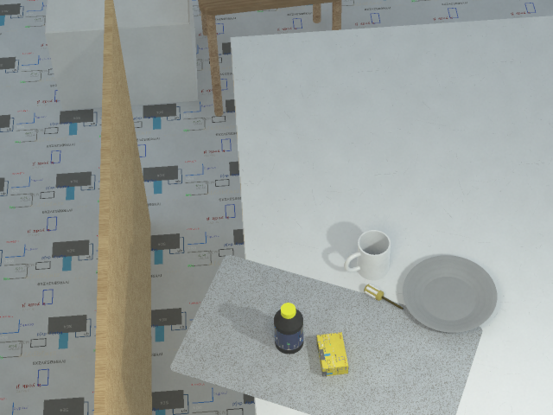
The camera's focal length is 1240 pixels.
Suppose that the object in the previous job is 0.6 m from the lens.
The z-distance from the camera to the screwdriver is 2.6 m.
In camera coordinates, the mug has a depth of 2.59 m.
